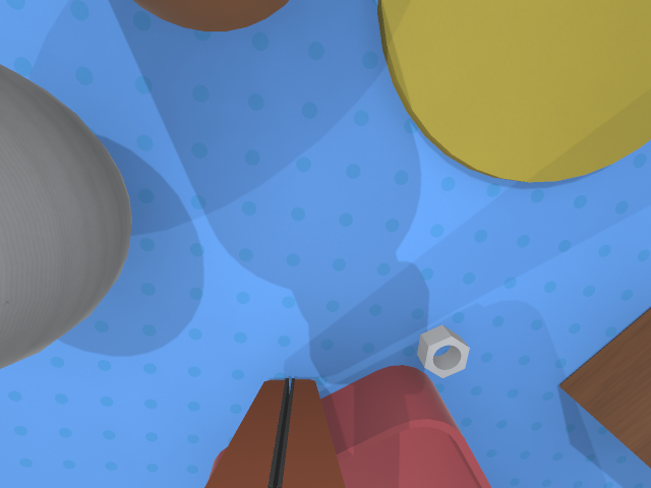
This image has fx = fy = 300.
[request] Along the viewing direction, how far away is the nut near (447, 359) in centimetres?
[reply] roughly 9.6 cm
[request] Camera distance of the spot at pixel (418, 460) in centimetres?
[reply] roughly 10.7 cm
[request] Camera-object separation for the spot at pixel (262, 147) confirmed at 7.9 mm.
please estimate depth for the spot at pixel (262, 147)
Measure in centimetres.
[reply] That 7.9 mm doesn't fit this picture. I'd estimate 7.9 cm.
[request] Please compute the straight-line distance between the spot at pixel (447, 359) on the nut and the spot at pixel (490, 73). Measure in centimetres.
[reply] roughly 8.2 cm
